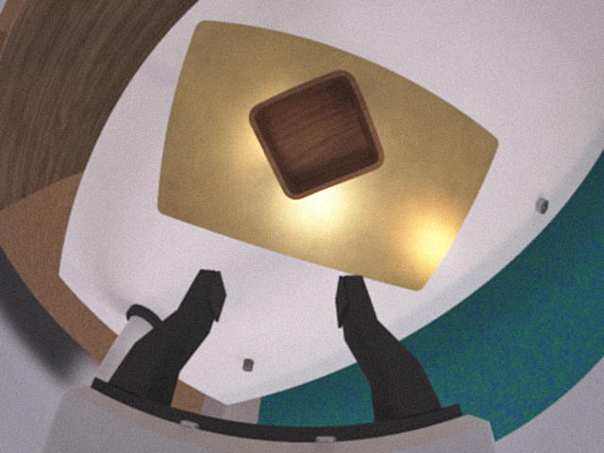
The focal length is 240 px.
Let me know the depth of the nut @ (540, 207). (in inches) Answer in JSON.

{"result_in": 10}

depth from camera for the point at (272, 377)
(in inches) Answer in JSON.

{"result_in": 18}

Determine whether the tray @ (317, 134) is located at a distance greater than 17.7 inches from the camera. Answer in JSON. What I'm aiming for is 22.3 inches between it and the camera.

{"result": false}

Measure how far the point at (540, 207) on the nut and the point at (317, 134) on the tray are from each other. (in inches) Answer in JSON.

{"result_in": 15.3}

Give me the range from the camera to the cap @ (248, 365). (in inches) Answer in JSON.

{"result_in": 16.1}

